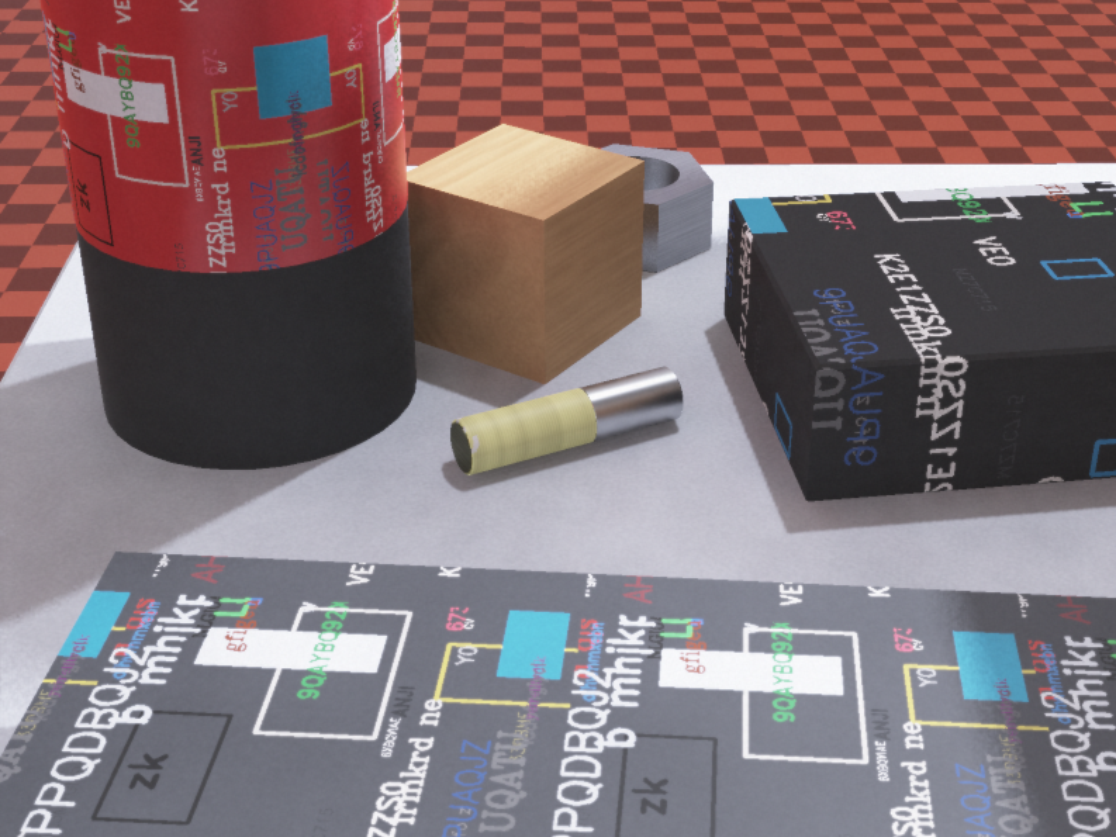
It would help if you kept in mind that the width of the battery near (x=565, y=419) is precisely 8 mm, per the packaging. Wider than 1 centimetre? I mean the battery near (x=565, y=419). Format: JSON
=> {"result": false}
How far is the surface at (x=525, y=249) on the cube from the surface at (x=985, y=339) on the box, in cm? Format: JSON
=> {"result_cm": 7.1}
